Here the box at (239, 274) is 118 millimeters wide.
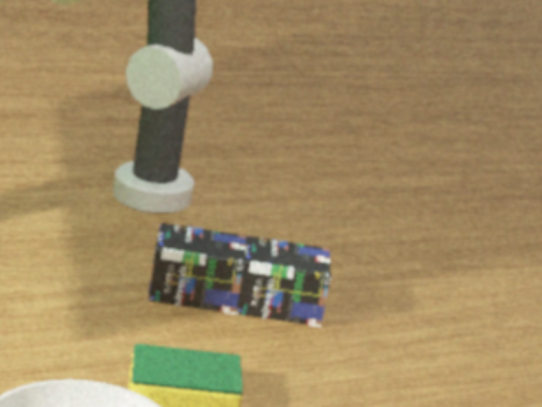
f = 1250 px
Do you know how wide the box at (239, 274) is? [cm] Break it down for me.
True size: about 11.8 cm (as stated)
No estimate is needed, so the answer is 11.8 cm.
